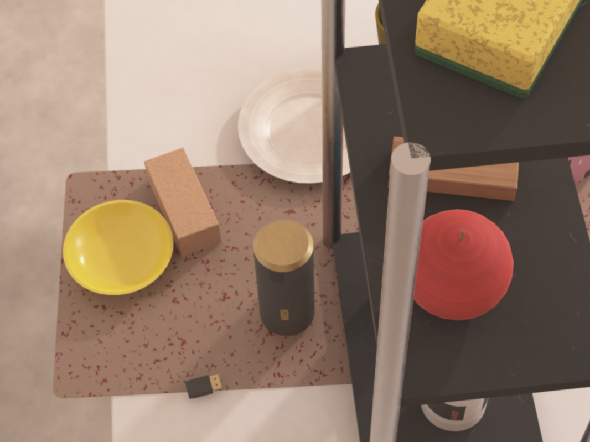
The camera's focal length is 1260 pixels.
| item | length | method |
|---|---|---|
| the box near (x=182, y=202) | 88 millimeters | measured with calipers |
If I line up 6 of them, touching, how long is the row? 528 millimeters
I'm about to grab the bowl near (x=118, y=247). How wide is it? 89 millimeters
